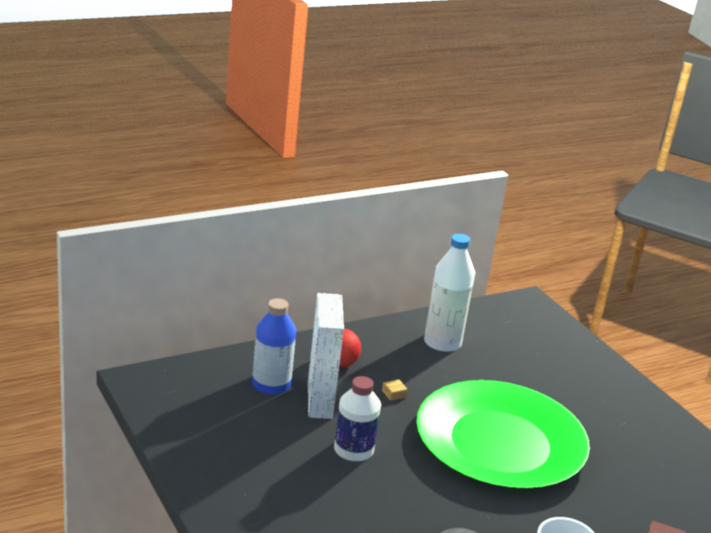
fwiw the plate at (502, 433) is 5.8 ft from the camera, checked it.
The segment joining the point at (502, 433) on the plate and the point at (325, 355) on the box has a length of 1 ft.
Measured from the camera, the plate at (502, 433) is 5.8 ft away.
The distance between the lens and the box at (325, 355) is 5.6 ft.
